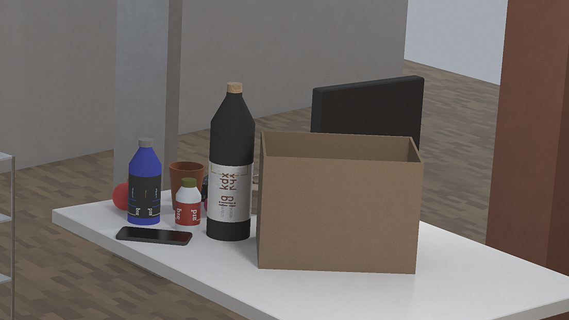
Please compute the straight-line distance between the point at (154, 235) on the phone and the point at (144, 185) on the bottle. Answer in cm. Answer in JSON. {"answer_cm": 12}
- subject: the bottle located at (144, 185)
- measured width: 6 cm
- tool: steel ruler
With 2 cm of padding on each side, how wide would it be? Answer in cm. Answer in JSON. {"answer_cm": 10}
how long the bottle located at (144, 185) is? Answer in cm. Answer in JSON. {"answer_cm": 16}
